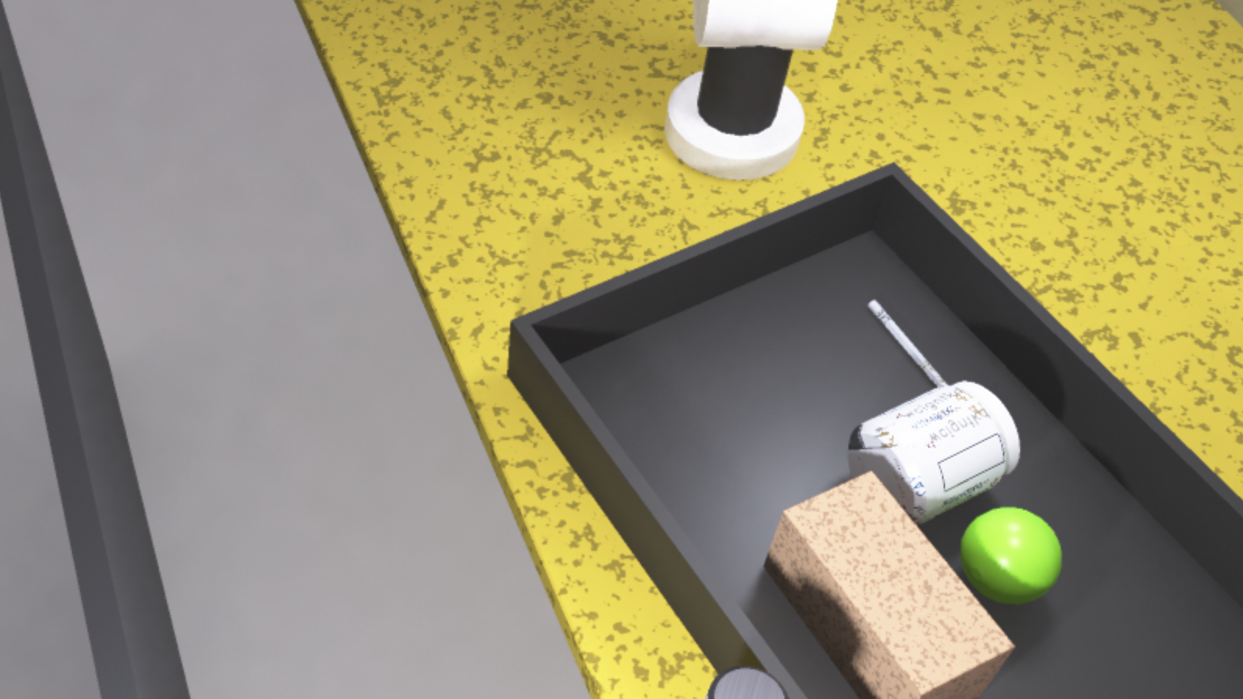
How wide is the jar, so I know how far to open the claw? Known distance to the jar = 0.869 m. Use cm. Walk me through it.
Depth = 86.9 cm (given)
Opposite edges: (879, 479), (1008, 415)
Span in pixels = sqrt((1008 - 879)**2 + (479 - 415)**2) = 144 px
Focal length ~ 1420 px
Actual span = depth * span in pixels / focal length = 86.9 * 144 / 1420 = 8.8 cm
